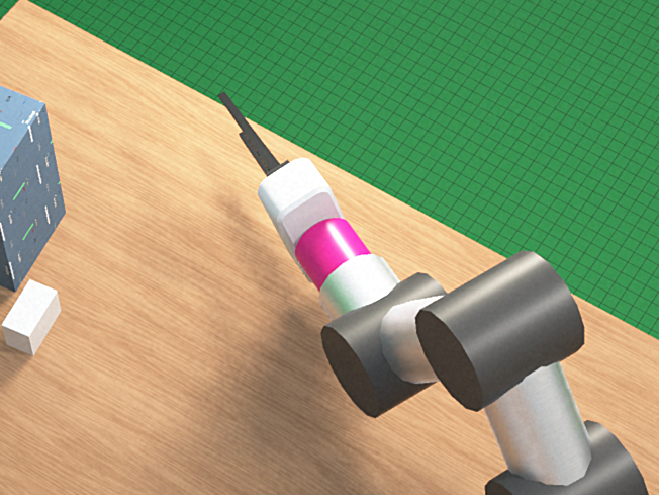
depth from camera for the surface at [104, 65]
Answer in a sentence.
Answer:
The depth at the surface at [104, 65] is 1.78 m.
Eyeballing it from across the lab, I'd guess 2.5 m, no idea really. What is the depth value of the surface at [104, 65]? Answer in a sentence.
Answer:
The surface at [104, 65] is at a depth of 1.78 m.
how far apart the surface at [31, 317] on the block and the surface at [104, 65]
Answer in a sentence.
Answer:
The vector from the surface at [31, 317] on the block to the surface at [104, 65] has a length of 0.29 m.
